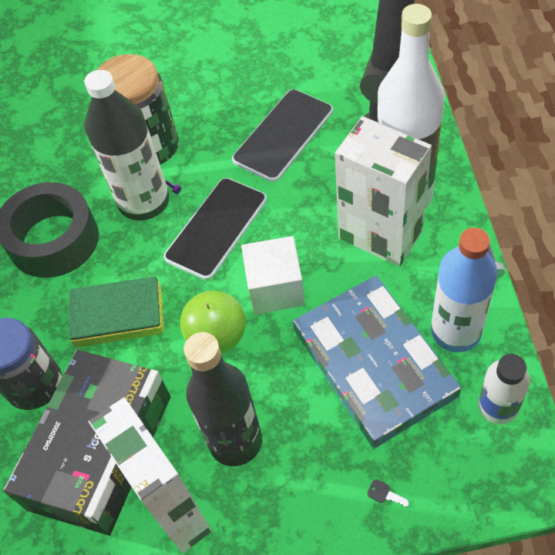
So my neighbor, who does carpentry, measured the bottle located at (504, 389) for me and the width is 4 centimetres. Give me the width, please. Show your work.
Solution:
True span = 4.0 cm (from the question)
No estimate is needed, so the answer is 4.0 cm.
